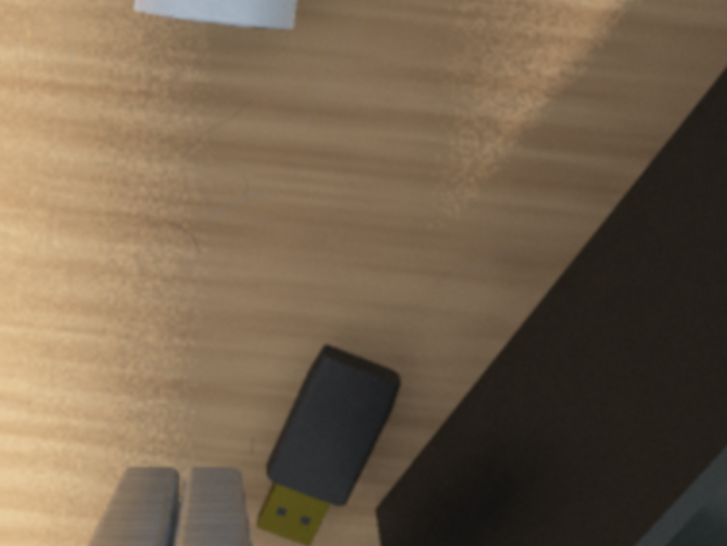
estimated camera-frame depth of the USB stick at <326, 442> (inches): 6.6
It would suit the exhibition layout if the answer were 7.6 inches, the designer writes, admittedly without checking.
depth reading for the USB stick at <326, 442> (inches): 6.6
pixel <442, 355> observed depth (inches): 6.8
